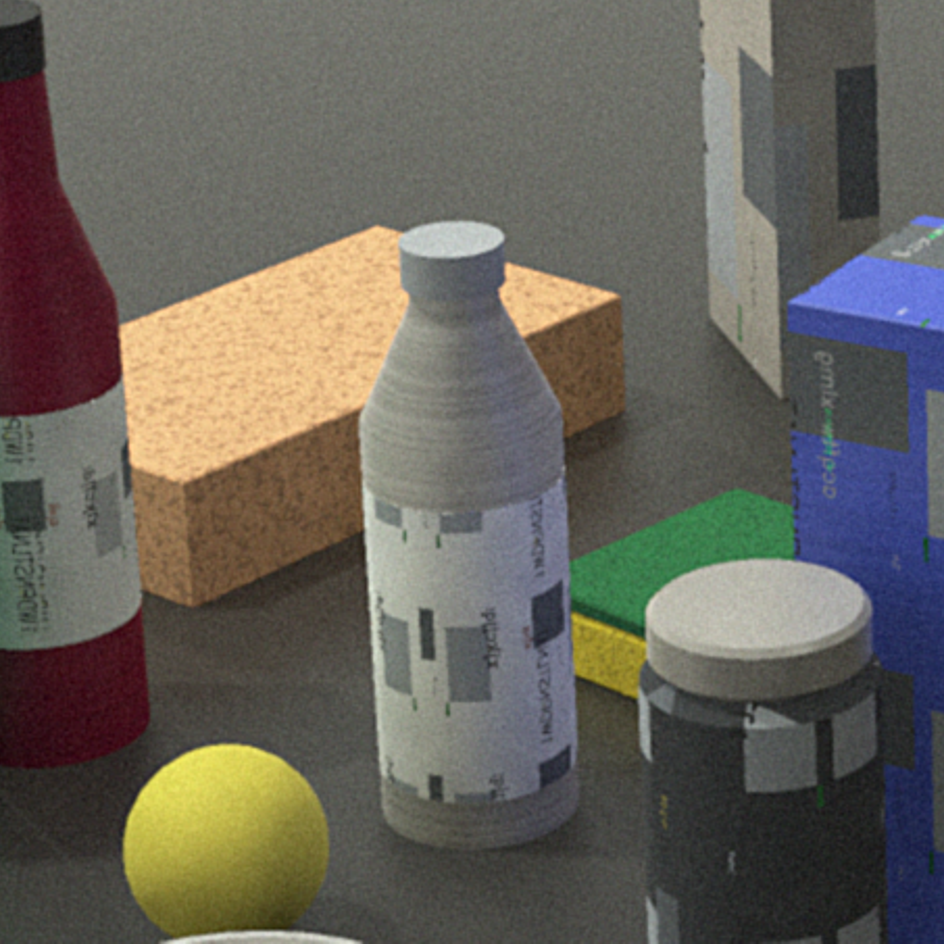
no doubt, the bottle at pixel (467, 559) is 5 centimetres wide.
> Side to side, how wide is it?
5 centimetres
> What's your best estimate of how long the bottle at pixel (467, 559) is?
16.2 centimetres
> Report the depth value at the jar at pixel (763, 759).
99.5 centimetres
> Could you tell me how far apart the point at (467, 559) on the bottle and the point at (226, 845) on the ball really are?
9.6 centimetres
